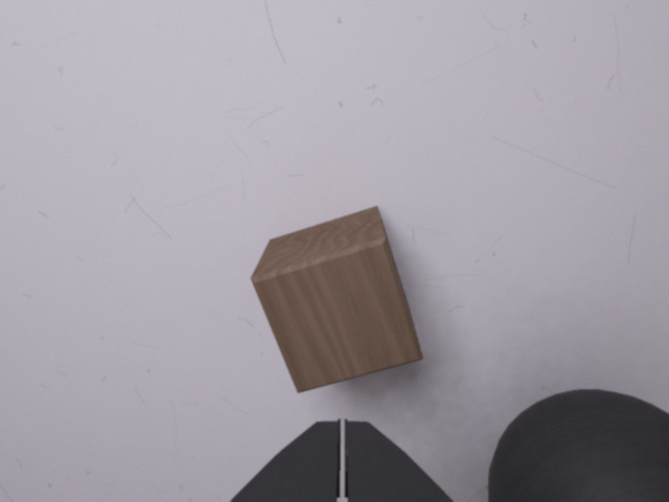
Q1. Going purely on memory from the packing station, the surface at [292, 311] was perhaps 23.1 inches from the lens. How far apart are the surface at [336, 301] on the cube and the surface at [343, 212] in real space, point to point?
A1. Roughly 1.5 inches.

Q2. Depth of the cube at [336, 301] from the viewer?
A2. Roughly 5 inches.

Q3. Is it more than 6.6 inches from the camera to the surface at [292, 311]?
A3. No.

